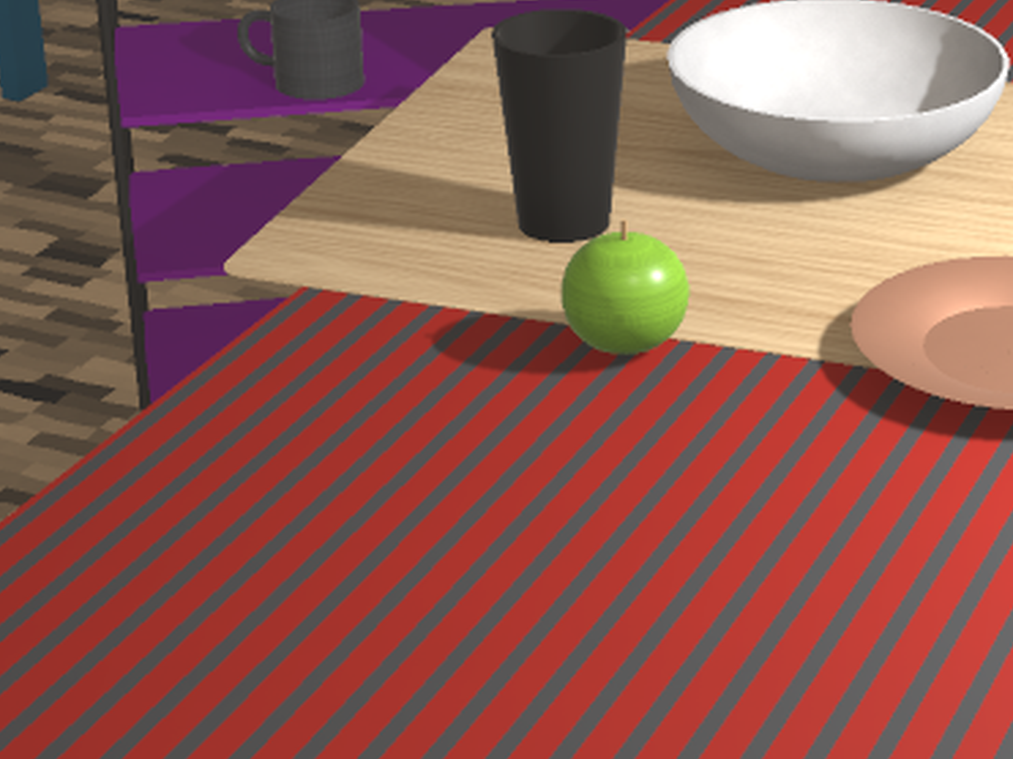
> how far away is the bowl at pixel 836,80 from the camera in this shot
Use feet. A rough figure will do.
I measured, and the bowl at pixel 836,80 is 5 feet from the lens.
5 feet.
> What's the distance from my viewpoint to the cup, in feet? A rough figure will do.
4 feet.
